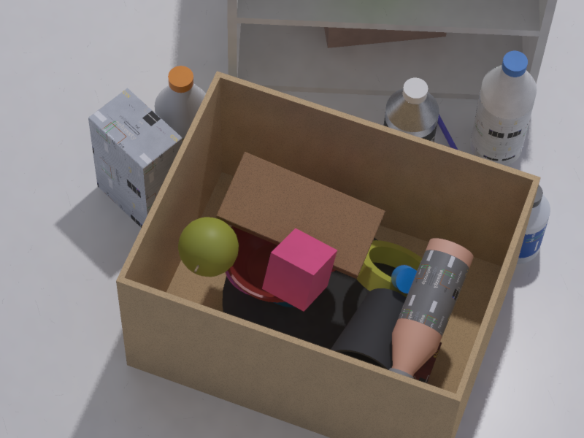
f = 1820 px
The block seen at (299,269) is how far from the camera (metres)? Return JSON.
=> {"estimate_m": 2.02}
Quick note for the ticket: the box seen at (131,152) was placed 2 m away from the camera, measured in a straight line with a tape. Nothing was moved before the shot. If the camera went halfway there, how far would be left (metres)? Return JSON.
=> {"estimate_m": 1}
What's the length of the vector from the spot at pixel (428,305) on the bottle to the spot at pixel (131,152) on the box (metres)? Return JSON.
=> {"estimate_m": 0.37}
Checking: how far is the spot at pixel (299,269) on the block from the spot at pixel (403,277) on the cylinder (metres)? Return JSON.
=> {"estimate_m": 0.15}
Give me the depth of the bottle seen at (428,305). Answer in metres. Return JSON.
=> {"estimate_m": 1.91}
